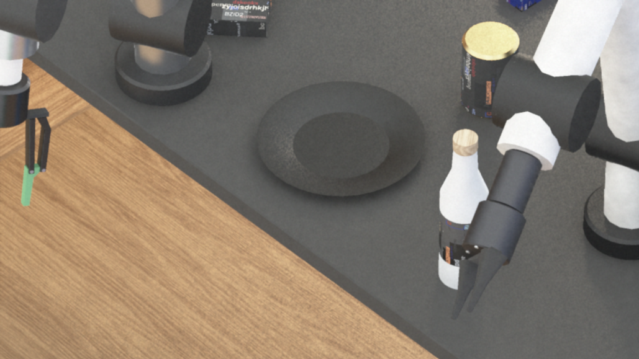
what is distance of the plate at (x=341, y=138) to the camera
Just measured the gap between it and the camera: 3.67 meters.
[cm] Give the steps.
Depth = 367.0 cm (given)
There's nothing to calculate: the depth is 367.0 cm.
